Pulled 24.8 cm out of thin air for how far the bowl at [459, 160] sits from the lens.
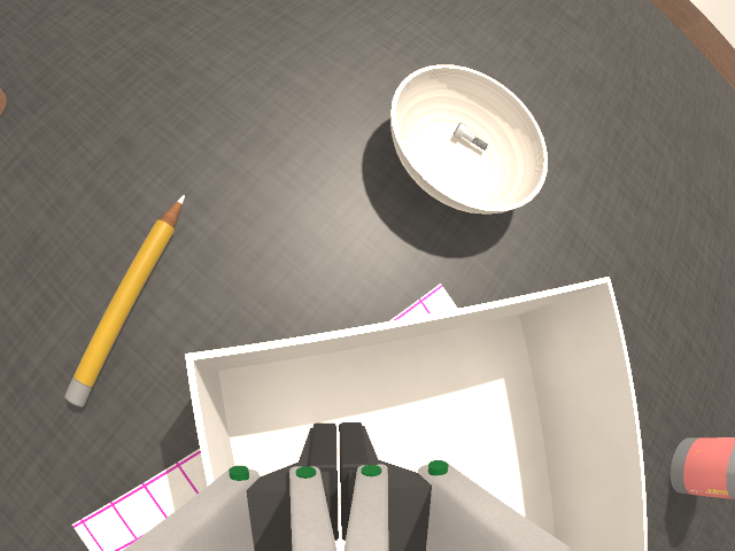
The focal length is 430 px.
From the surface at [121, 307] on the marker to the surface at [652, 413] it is 38.5 cm.
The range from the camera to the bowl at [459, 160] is 29 cm.
